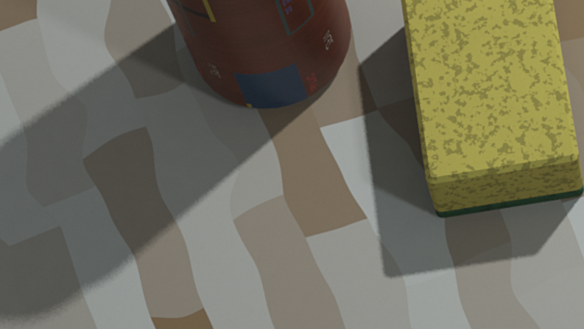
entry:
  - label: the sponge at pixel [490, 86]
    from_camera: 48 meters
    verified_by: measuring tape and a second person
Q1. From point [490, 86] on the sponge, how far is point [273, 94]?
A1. 0.095 meters.

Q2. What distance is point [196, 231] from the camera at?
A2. 1.058 meters.

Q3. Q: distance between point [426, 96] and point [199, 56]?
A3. 0.097 meters.

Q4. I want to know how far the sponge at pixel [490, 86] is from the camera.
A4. About 1.018 meters, going by the photo. Is 48 meters a typo?

